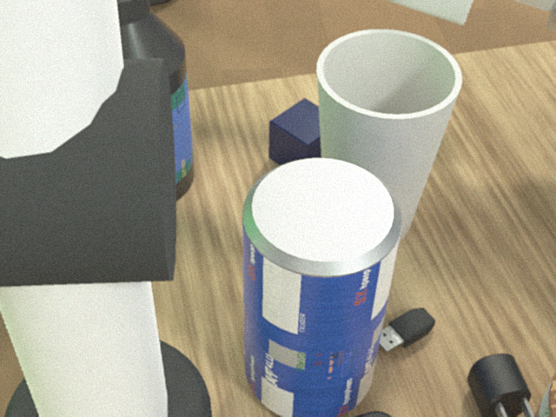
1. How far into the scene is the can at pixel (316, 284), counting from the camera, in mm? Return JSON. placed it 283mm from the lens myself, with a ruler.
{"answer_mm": 283}
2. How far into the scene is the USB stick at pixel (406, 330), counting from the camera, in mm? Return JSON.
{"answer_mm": 380}
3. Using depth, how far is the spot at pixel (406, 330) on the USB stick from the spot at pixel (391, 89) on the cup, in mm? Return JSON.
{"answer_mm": 117}
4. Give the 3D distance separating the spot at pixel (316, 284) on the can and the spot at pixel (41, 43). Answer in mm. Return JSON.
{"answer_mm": 134}
